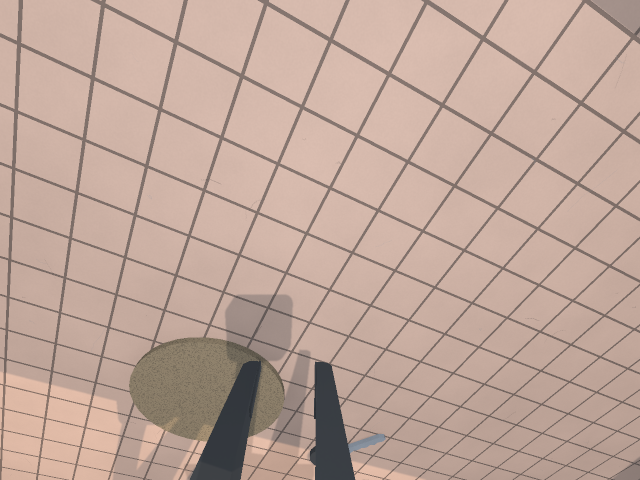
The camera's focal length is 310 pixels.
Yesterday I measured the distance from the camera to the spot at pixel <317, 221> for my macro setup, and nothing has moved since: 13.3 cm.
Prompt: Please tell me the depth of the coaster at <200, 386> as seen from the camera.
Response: That's 17.4 cm.

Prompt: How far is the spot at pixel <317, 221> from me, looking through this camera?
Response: I'll go with the given 13.3 cm.

